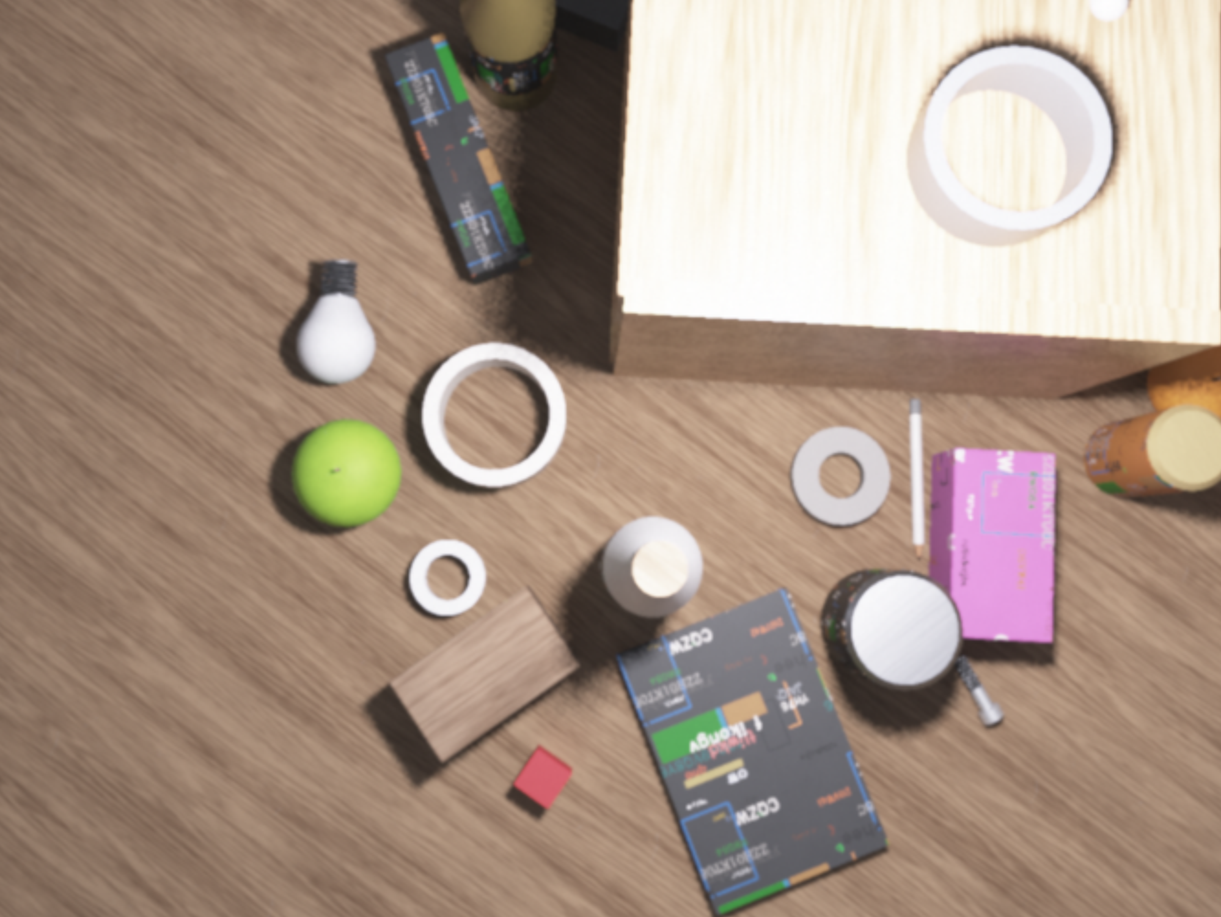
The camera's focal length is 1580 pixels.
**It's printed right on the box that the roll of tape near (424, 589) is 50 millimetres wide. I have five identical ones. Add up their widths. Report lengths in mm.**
Going by the figure you gave, it's 250 millimetres.

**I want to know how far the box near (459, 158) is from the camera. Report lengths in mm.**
1093 millimetres from the camera.

